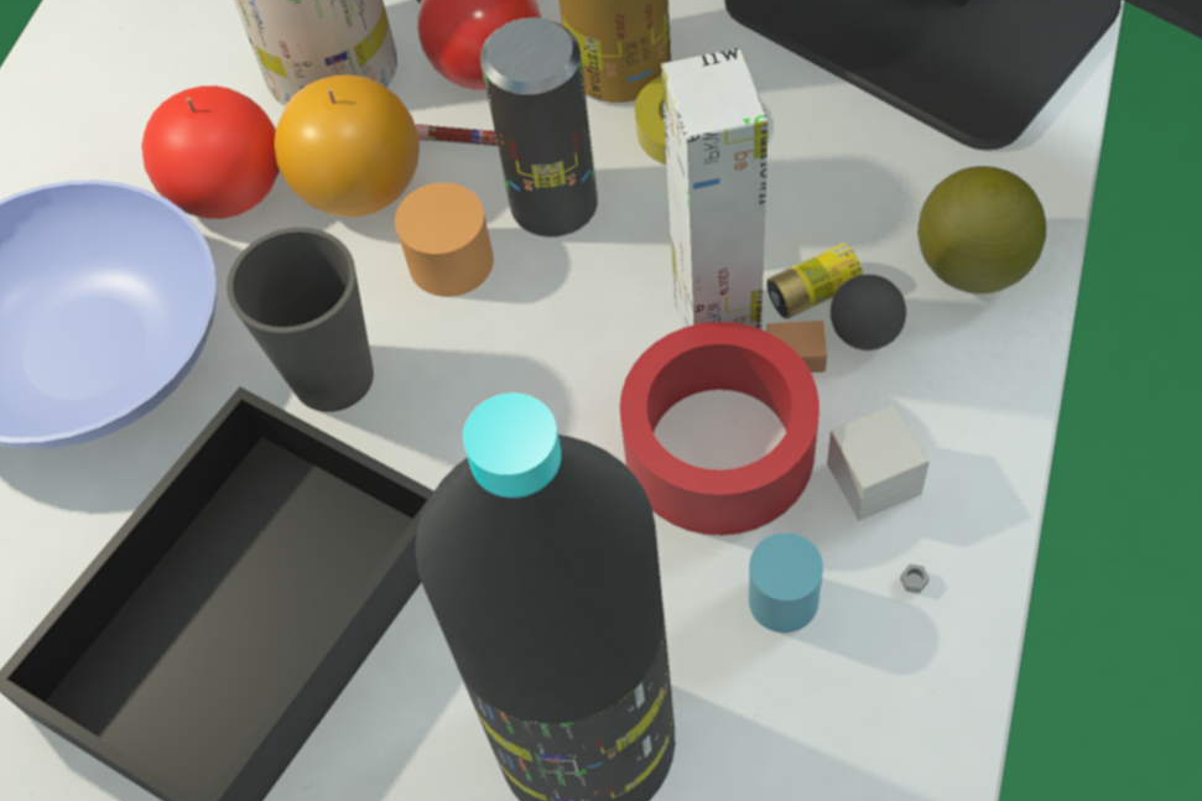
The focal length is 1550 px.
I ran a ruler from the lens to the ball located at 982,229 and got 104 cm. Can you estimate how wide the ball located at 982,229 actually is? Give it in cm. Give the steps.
Distance = 104.0 cm (given)
Endpoints: (917, 230), (1046, 230)
Size in the image = 1046 - 917 = 129 px
Physical size = distance * size in the image / focal length = 104.0 * 129 / 1550 = 8.7 cm
